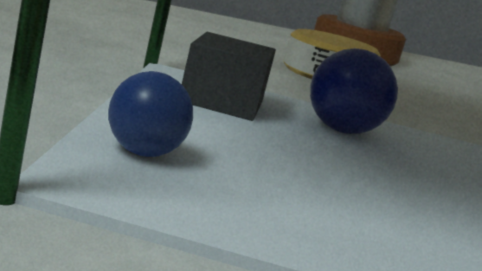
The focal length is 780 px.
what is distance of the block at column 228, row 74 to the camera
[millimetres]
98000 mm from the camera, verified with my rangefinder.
Roughly 499 mm. The 98000 mm figure must have the wrong number or unit.
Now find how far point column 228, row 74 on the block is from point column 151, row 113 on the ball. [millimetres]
approx 141 mm
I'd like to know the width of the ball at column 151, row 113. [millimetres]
Roughly 41 mm.
